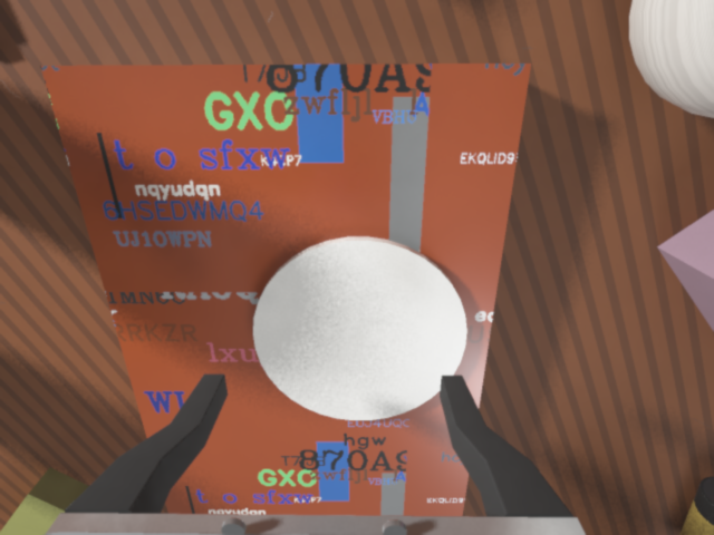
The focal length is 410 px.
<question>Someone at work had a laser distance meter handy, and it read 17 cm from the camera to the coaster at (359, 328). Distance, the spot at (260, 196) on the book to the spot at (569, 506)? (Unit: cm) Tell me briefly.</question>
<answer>Straight line: 25.3 cm.</answer>
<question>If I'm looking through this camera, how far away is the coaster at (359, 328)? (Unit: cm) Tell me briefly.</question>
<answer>The camera is 17 cm from the coaster at (359, 328).</answer>
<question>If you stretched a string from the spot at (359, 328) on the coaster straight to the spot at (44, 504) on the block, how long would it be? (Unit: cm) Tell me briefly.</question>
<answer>21 cm</answer>
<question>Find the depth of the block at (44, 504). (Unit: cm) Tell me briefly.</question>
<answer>The depth is 22.7 cm.</answer>
